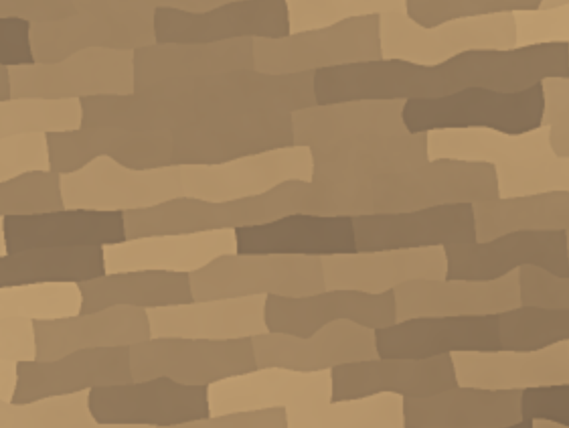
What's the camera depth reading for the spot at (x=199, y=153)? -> About 0.21 metres.
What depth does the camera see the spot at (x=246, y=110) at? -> It's 0.21 metres away.
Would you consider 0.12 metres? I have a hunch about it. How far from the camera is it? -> Looks like 0.21 metres.
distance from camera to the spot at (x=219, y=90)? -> Roughly 0.21 metres.
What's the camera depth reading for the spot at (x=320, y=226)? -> About 0.2 metres from the camera.
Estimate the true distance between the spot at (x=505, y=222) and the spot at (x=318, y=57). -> Looks like 0.06 metres.
